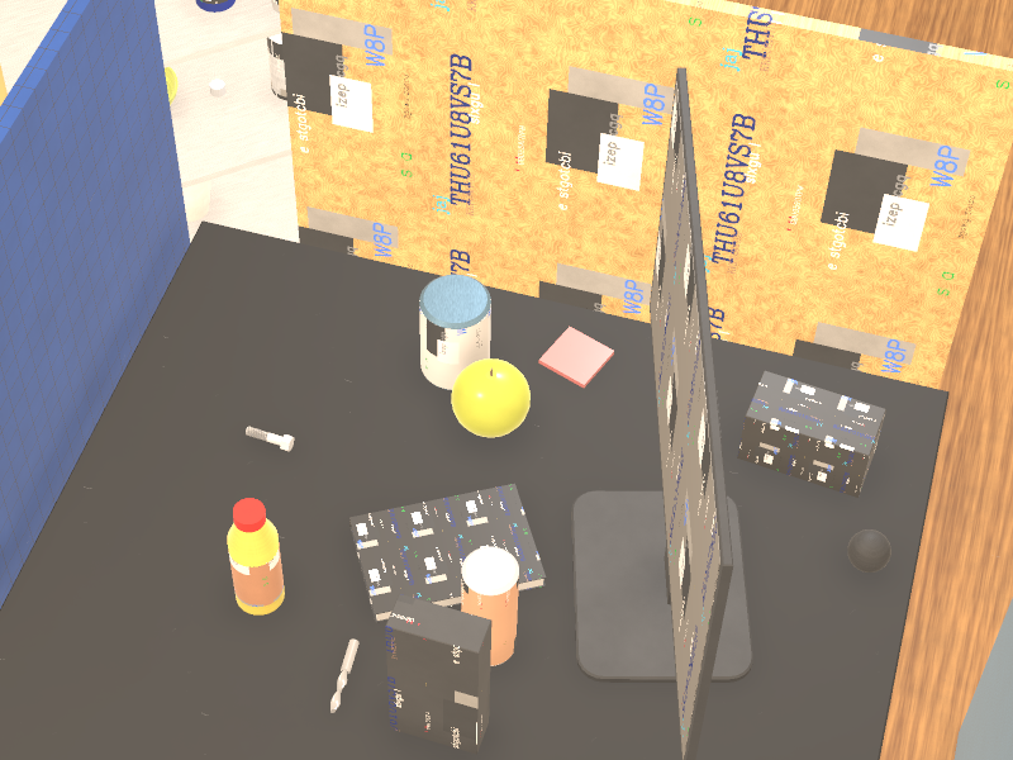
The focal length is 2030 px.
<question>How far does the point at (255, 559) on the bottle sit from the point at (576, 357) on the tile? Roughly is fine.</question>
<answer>46 cm</answer>
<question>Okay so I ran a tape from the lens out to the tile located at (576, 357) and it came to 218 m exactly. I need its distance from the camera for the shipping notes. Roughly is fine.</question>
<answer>I think there's been a mix-up: it looks like 218 cm, not 218 m.</answer>
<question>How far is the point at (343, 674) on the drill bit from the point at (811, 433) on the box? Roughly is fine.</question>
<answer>52 cm</answer>
